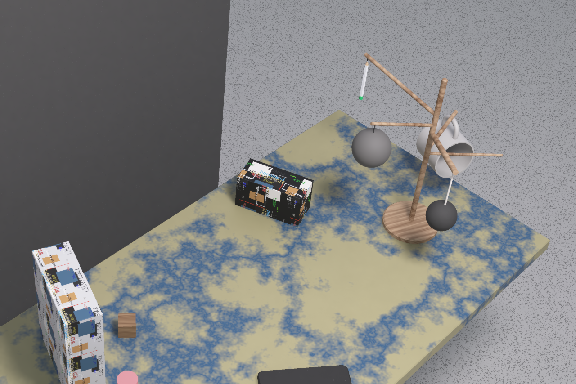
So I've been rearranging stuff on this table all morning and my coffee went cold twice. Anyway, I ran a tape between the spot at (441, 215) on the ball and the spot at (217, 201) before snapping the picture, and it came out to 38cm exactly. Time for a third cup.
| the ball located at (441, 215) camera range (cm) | 147 |
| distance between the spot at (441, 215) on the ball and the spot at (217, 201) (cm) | 38 |
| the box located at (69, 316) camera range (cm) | 126 |
